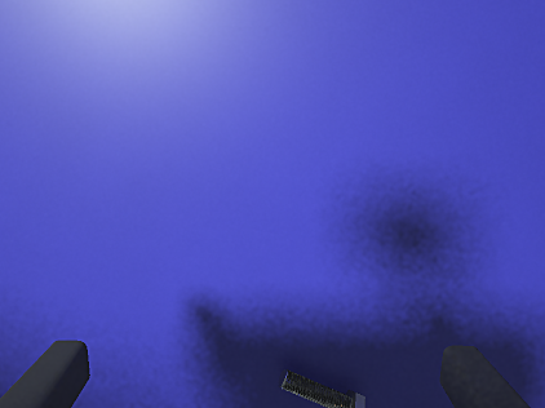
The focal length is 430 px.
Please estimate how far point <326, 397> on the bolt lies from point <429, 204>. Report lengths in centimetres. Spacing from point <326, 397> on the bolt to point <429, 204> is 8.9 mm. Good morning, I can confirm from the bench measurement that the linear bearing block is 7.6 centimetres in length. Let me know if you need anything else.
8.9 mm can't be right. It looks like about 8.9 centimetres.
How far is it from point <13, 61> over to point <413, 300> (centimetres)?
17.7 centimetres.
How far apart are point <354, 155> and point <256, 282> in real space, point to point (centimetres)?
6.4 centimetres.
